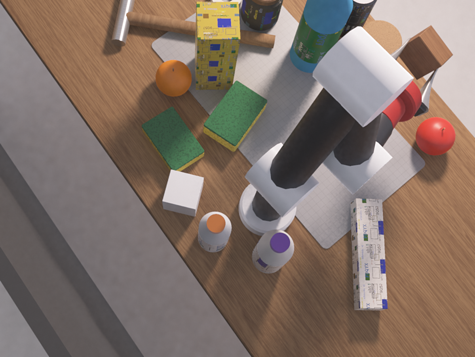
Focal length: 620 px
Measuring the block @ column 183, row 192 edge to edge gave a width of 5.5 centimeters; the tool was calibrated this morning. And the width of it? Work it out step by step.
Real size ≈ 5.5 cm (your figure)
No estimate is needed, so the answer is 5.5 cm.
